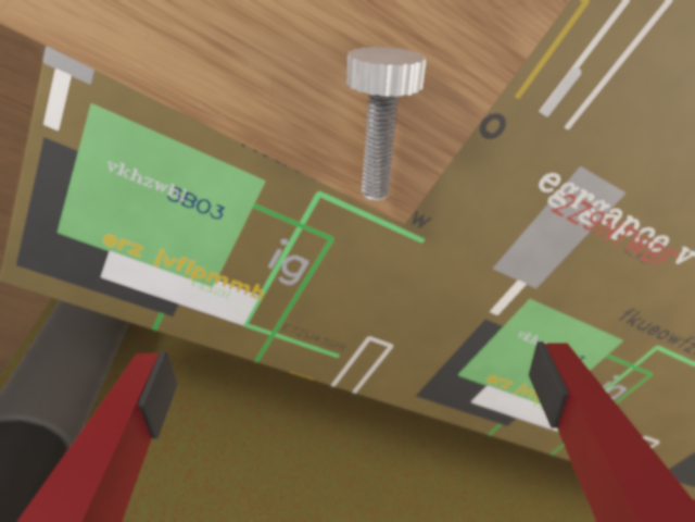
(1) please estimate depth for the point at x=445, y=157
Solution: 14.6 inches
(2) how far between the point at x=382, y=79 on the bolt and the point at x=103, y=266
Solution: 10.8 inches
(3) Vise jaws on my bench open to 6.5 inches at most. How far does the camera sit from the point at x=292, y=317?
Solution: 17.8 inches
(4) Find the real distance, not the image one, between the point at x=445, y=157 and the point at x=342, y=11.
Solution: 5 inches
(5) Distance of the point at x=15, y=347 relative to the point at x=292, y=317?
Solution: 57.6 inches
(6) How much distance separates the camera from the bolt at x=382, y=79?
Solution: 11.3 inches
